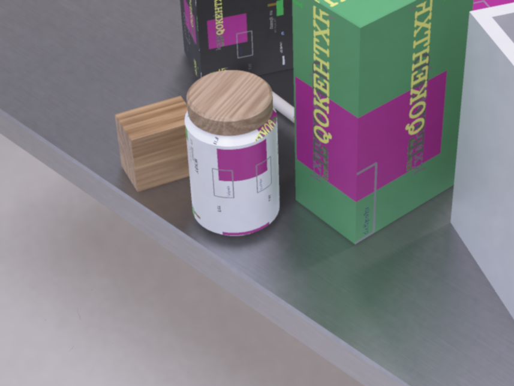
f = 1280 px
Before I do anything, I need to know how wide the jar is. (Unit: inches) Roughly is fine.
2 inches.
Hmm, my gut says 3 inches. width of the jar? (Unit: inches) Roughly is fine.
2 inches.
